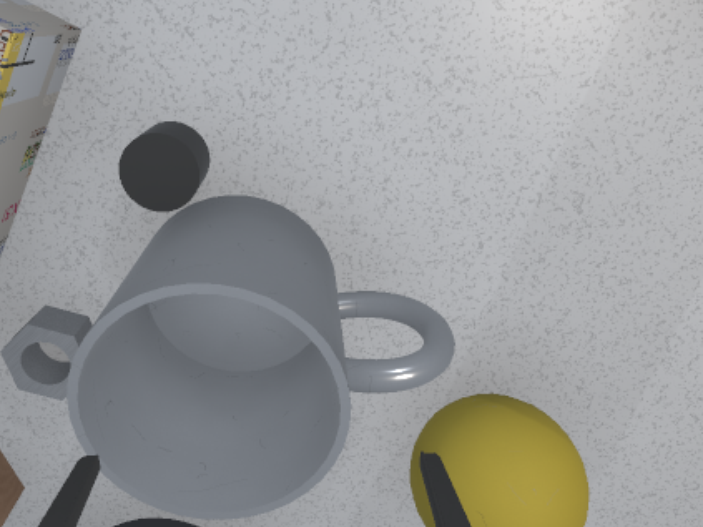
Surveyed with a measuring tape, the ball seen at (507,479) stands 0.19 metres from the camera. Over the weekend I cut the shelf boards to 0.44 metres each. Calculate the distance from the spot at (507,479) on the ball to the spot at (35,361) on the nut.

0.17 metres

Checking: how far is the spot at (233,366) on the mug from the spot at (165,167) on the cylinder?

0.09 metres

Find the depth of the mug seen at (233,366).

0.22 metres

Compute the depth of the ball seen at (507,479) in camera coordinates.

0.19 metres

